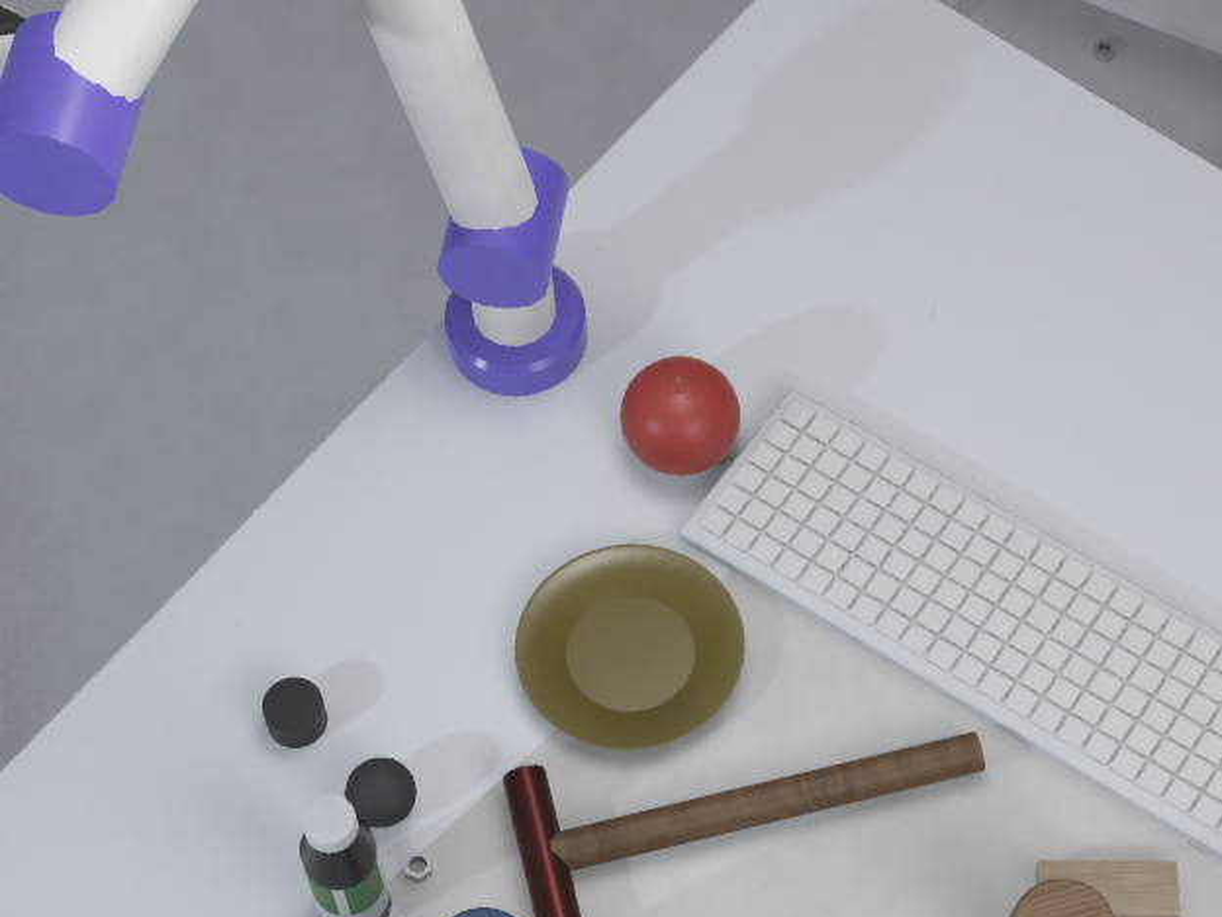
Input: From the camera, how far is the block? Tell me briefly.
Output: 1.79 meters from the camera.
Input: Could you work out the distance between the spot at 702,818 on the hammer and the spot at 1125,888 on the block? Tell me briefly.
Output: I get 0.26 meters.
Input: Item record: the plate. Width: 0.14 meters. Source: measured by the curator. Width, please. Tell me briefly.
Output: 0.14 meters
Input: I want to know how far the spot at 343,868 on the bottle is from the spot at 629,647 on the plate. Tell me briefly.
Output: It comes to 0.26 meters.
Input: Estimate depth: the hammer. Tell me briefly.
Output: That's 1.76 meters.
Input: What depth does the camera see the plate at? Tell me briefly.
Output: 1.84 meters from the camera.
